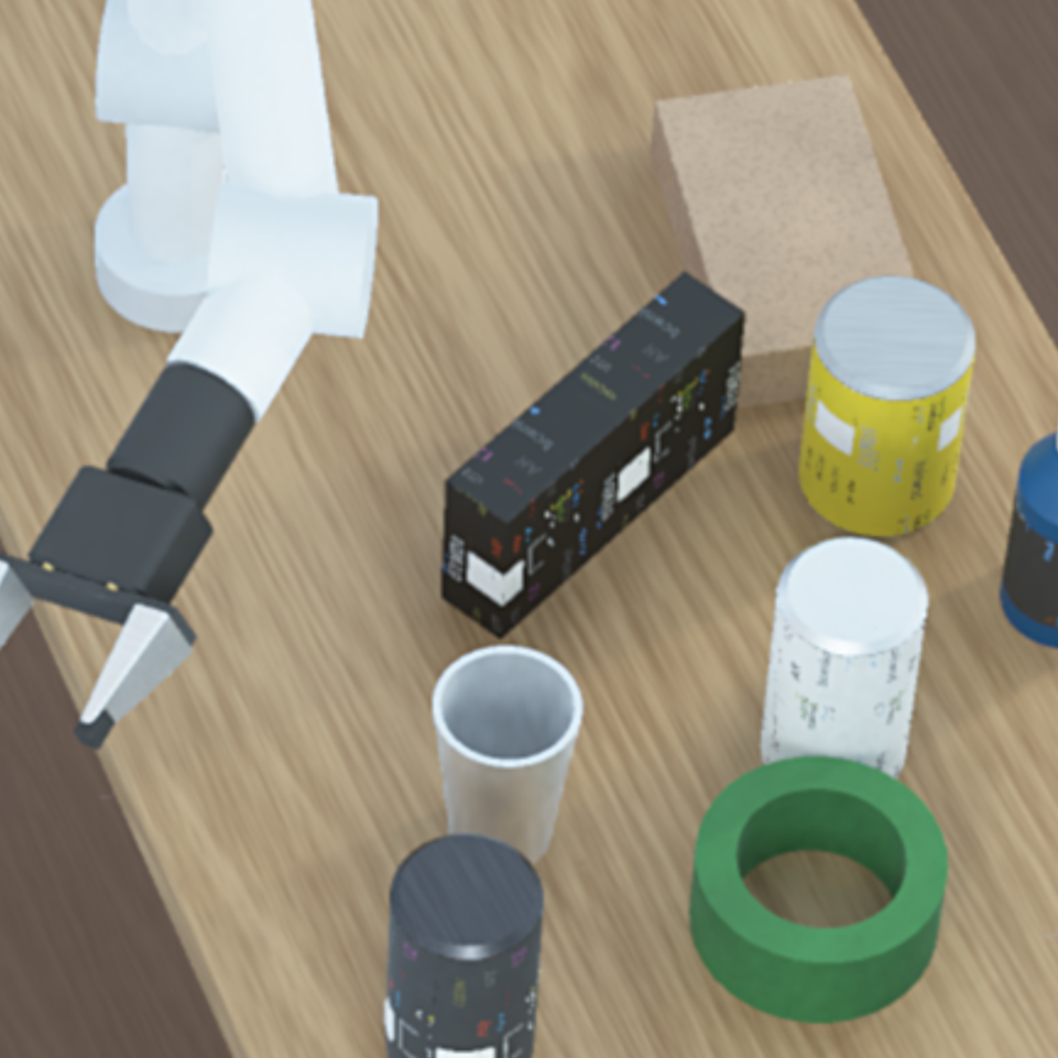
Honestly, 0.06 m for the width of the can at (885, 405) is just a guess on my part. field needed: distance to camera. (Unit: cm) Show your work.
Physical span: about 7.1 cm
Edge pixels: (810, 395), (963, 417)
Apparent span = sqrt((963 - 810)^2 + (417 - 395)^2) = 155 px
Focal length: about 6300 px
Distance from the camera = focal length * physical span / apparent span = 6300 * 7.1 / 155 = 288.6 cm
